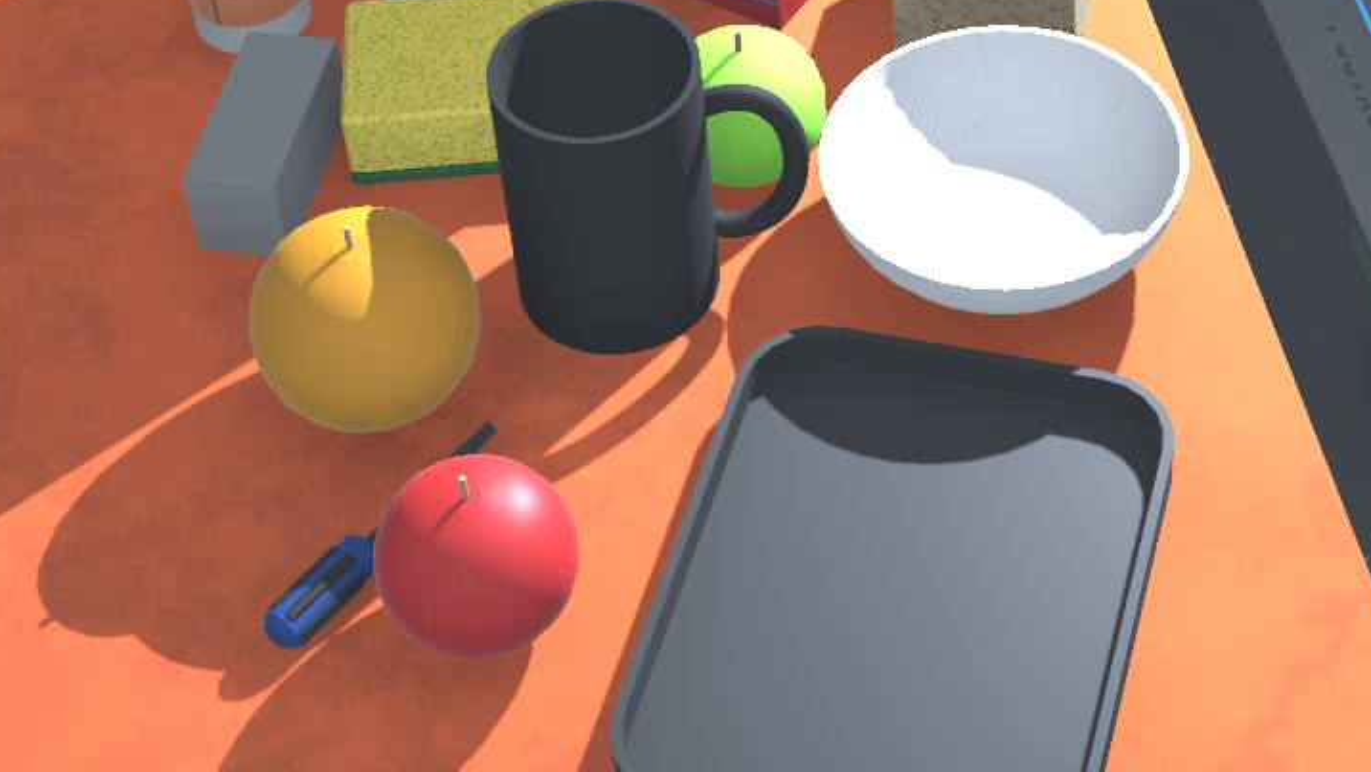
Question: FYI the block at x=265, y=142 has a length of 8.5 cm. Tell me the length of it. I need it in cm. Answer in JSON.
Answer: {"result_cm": 8.5}

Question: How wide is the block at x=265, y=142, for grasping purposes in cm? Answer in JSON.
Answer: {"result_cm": 4.6}

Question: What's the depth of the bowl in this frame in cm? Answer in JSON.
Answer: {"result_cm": 116.2}

